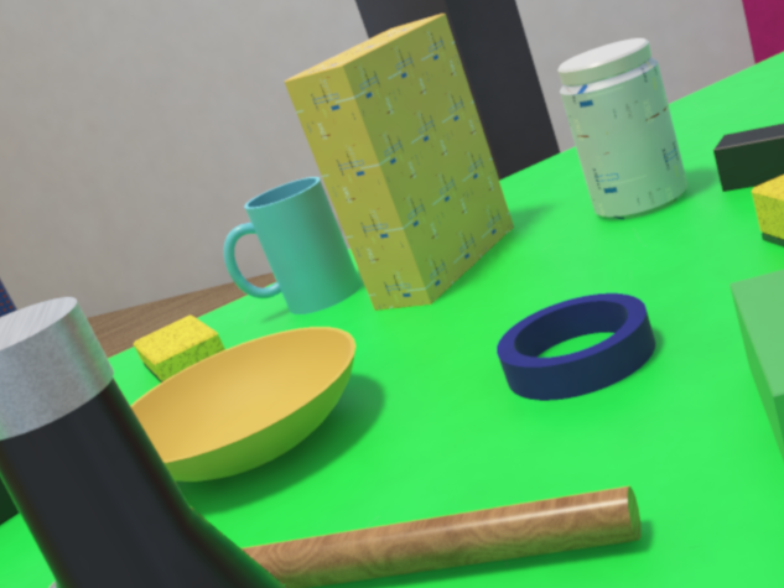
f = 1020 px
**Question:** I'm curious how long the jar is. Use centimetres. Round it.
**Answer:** 14 cm.

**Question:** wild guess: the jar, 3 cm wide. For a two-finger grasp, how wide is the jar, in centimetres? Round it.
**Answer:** 8 cm.

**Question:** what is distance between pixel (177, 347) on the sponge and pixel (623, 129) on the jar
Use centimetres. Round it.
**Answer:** 42 cm.

